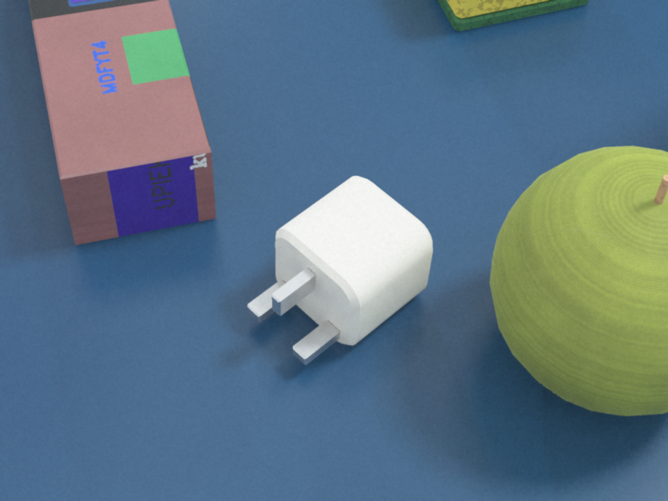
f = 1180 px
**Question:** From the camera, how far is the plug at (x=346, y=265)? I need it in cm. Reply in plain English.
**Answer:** Close to 36.7 centimetres.

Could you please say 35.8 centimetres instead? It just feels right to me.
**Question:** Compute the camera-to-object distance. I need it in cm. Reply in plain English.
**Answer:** That's 36.7 centimetres.

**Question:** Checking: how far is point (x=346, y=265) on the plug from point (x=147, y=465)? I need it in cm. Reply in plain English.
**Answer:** Roughly 8.7 centimetres.

